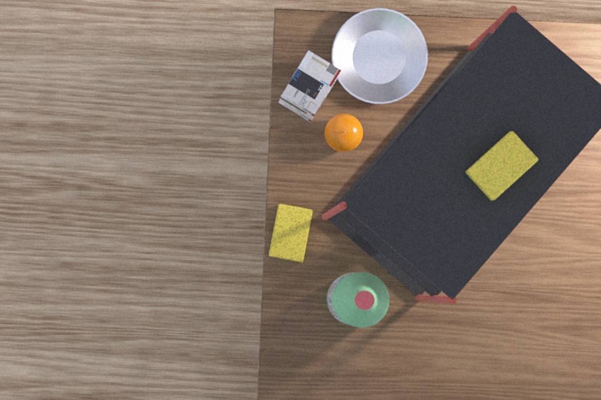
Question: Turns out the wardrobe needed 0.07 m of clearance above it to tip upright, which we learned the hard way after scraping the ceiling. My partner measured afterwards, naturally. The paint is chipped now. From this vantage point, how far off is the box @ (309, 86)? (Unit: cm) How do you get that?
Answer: Real size: about 6.3 cm
Edges: (292, 76), (325, 96)
Size in pixels = sqrt((325 - 292)^2 + (96 - 76)^2) = 39 px
Focal length: about 2300 px
Distance = focal length * real size / size in pixels = 2300 * 6.3 / 39 = 371.5 cm
